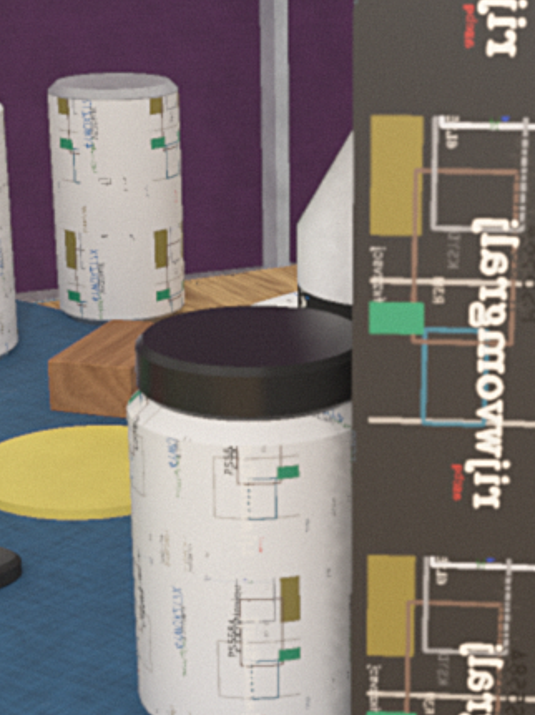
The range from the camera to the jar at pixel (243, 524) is 456 millimetres.
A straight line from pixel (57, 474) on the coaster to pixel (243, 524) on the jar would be 240 millimetres long.
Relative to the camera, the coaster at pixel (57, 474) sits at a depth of 683 millimetres.
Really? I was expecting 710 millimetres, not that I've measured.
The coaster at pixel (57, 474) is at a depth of 683 millimetres.
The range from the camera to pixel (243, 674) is 469 millimetres.
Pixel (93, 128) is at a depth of 865 millimetres.
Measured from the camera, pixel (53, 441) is 720 millimetres away.
